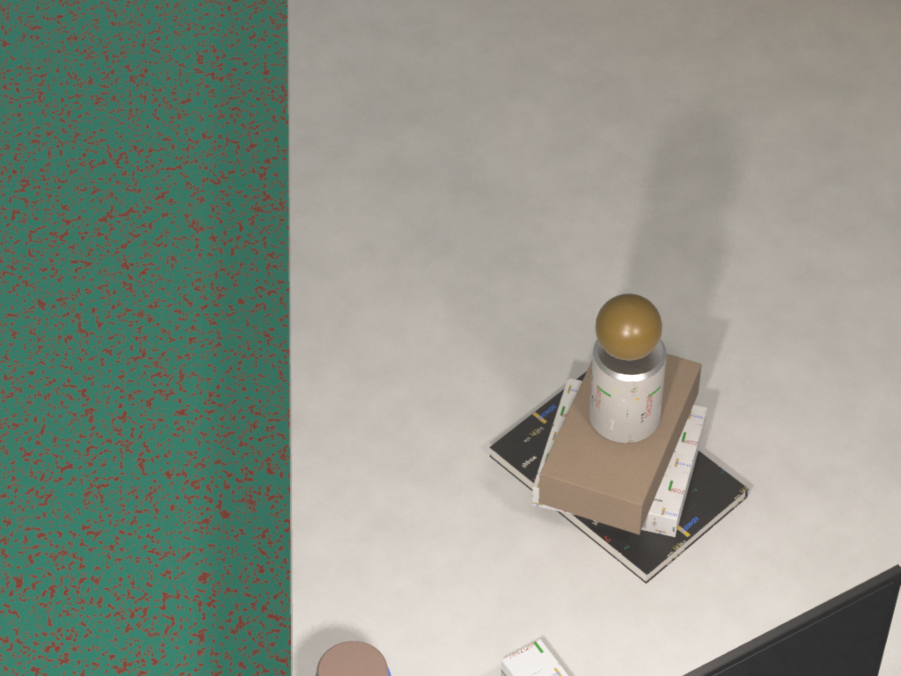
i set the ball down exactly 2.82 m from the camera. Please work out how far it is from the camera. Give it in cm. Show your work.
Distance from the camera = 282.0 cm, as given
No estimate is needed, so the answer is 282.0 cm.
